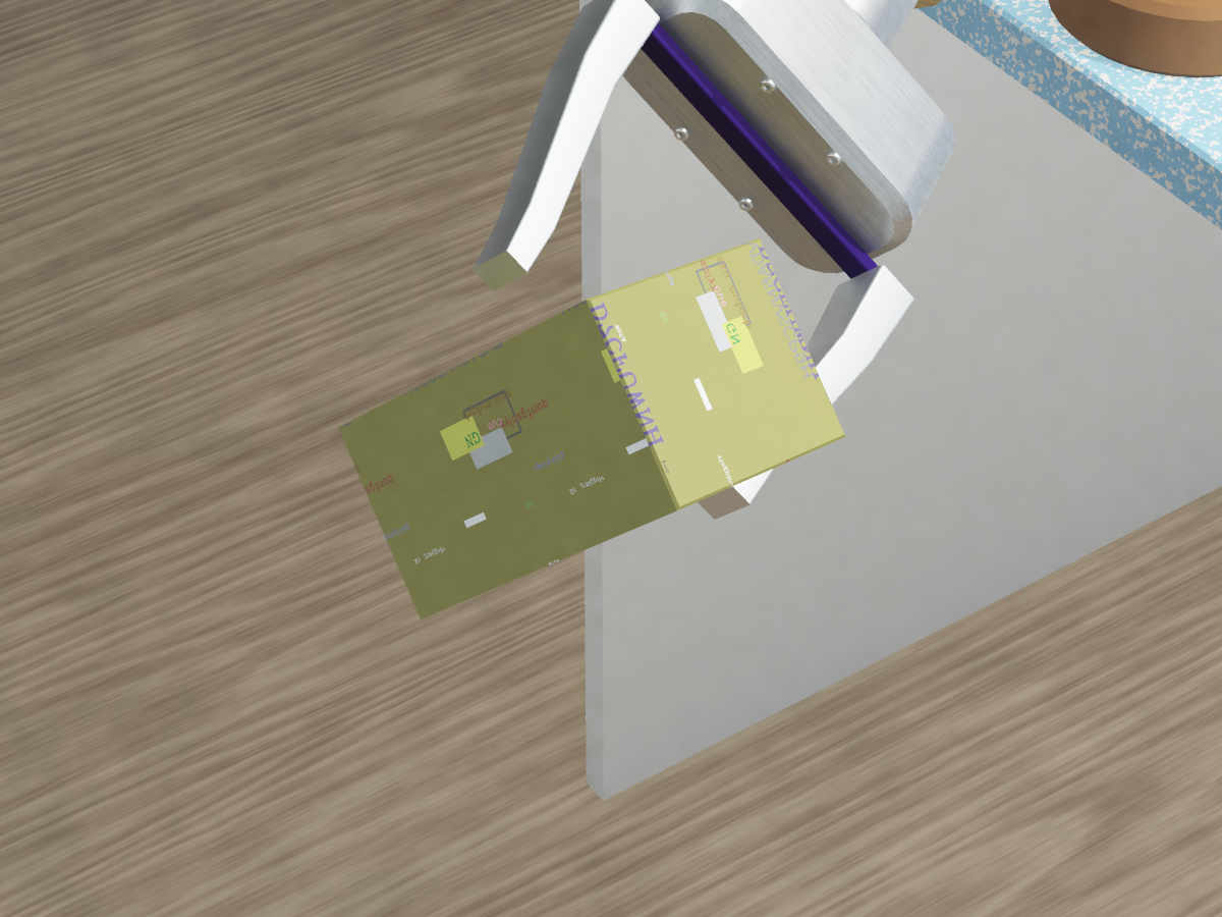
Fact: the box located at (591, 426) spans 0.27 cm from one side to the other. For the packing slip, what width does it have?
That 0.27 cm doesn't fit this picture. I'd estimate 6.5 cm.

